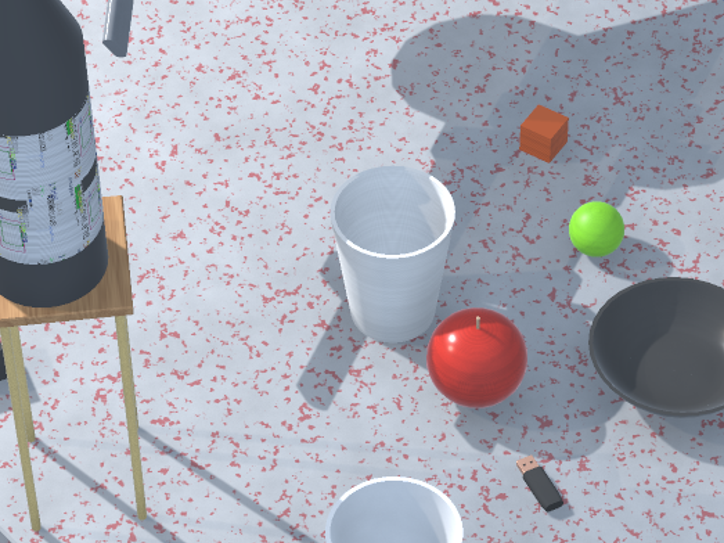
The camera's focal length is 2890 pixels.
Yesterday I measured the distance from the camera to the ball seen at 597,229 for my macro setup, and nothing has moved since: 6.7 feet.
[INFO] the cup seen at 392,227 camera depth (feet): 6.6
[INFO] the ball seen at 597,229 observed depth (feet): 6.7
